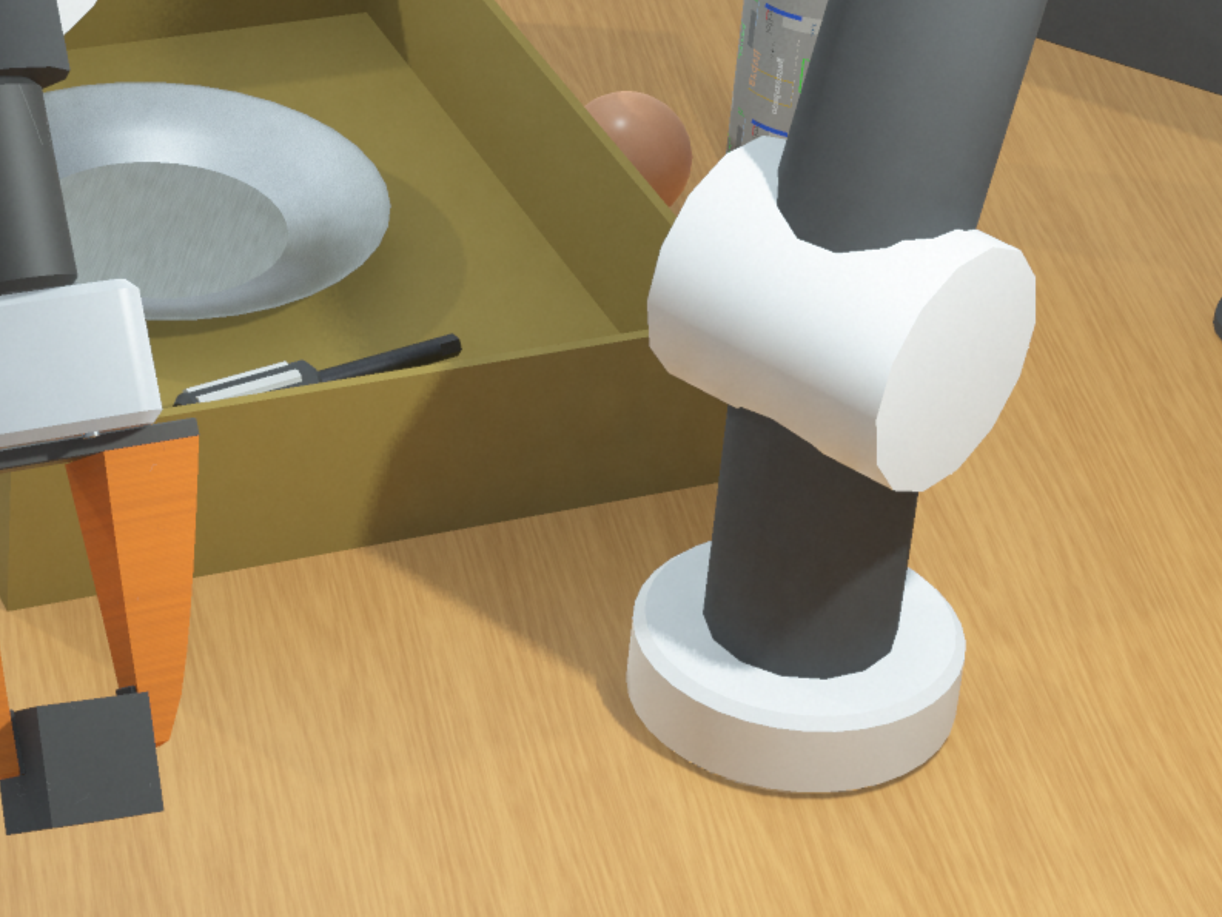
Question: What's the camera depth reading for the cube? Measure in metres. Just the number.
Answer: 1.29

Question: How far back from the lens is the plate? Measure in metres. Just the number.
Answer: 1.91

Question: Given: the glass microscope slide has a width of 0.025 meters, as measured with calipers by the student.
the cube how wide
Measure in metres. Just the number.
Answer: 0.04

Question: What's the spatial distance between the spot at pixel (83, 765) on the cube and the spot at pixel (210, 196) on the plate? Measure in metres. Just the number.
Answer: 0.64

